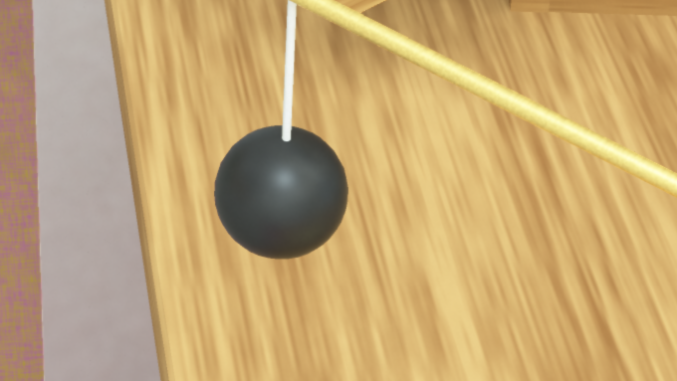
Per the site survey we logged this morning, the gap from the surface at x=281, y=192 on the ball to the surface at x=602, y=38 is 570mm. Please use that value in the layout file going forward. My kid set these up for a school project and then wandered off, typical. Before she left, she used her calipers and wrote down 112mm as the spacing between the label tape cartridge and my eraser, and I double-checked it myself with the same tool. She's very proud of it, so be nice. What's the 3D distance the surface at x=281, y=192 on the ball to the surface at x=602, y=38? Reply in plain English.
Straight line: 570mm.
